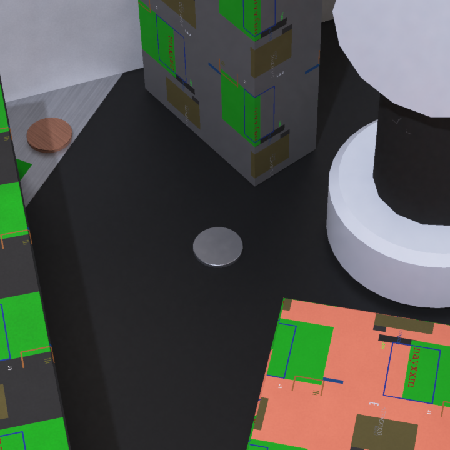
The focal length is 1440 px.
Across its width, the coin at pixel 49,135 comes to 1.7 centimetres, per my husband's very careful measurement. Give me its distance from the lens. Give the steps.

Physical size ≈ 1.7 cm (your figure)
Opposite edges: (26, 139), (71, 131)
Apparent size = √((71 - 26)² + (139 - 131)²) = 46 px
Distance = focal length · physical size / apparent size = 1440 · 1.7 / 46 = 53.2 cm
